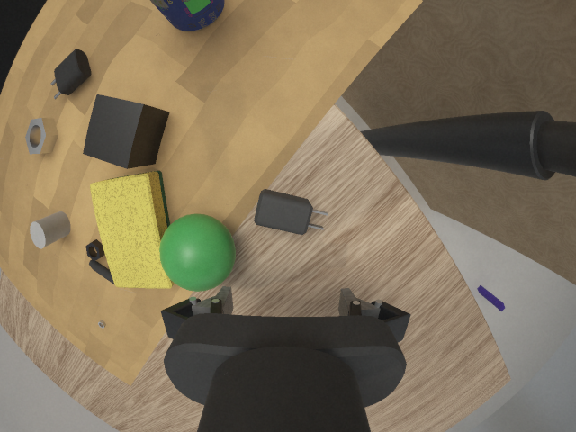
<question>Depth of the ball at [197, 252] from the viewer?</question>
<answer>Roughly 16.6 cm.</answer>
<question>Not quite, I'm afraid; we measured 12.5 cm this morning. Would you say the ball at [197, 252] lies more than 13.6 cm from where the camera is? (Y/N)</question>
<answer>N</answer>
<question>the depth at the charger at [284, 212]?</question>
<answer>The depth is 14.6 cm.</answer>
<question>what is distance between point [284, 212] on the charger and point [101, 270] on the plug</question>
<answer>I get 15.8 cm.</answer>
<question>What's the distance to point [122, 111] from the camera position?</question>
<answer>Depth: 11.1 cm.</answer>
